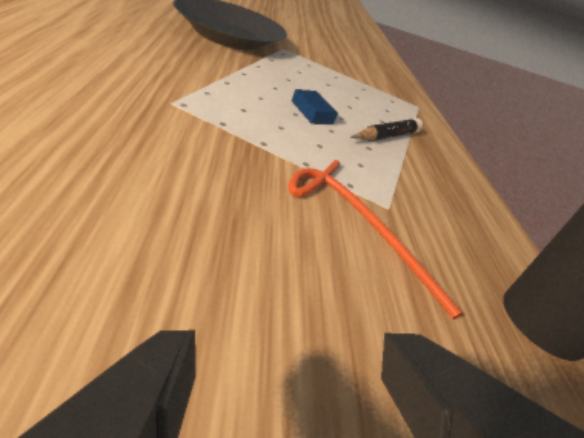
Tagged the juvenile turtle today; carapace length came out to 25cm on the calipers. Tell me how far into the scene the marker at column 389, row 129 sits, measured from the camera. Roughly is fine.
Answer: Looks like 39cm.
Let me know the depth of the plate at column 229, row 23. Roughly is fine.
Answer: Approximately 53cm.
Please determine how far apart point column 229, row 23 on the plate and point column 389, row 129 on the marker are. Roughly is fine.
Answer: My estimate is 31cm.
